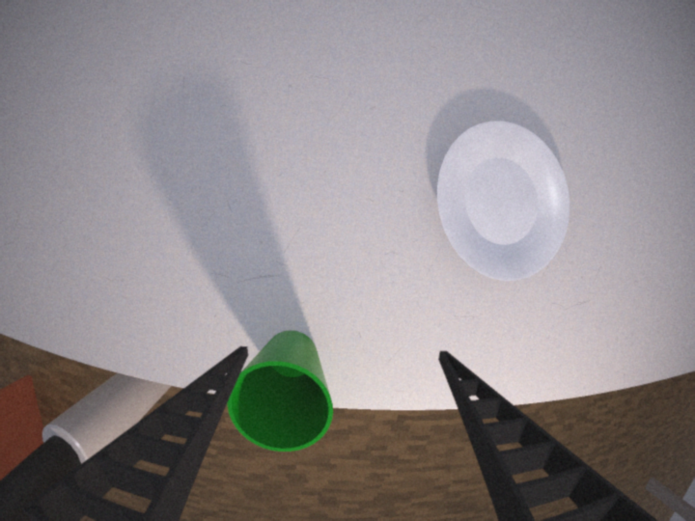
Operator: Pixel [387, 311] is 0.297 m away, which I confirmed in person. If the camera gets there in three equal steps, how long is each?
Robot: That would be 0.099 m.
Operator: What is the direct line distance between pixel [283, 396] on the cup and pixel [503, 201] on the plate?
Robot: I get 0.268 m.
